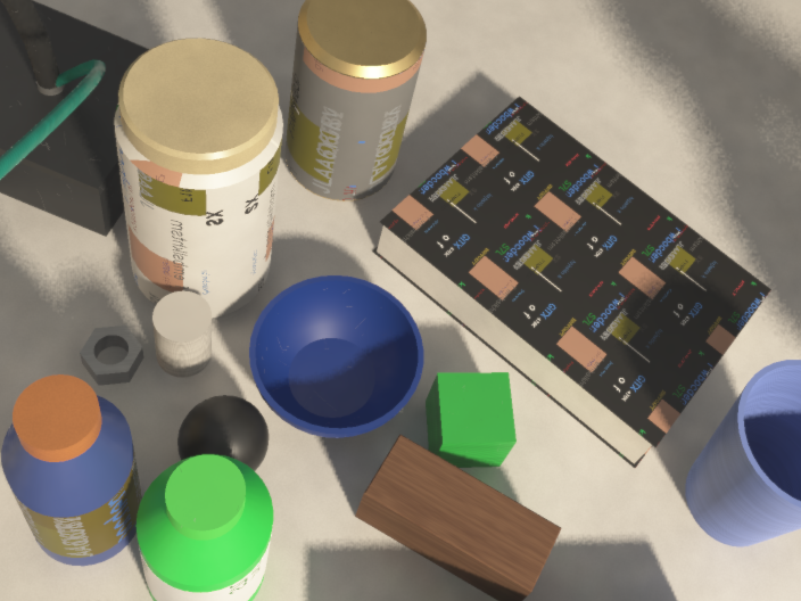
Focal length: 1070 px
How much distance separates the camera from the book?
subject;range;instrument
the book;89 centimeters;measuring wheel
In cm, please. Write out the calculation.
Distance ≈ 89.0 cm, as given
There's nothing to calculate: the depth is 89.0 cm.
